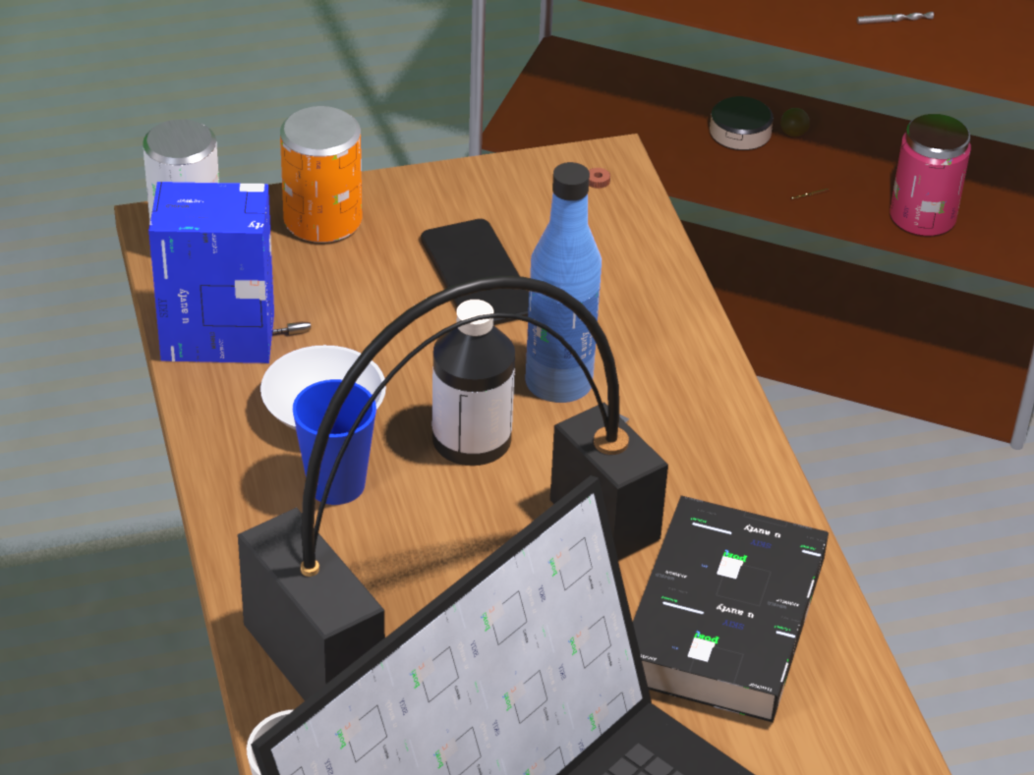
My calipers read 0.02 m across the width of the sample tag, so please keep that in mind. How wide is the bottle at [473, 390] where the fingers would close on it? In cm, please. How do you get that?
Distance ≈ 202.8 cm
Edges: (432, 391), (513, 391)
Size in pixels = 513 - 432 = 81 px
Focal length ≈ 2430 px
Actual size = distance · size in pixels / focal length = 202.8 · 81 / 2430 = 6.8 cm
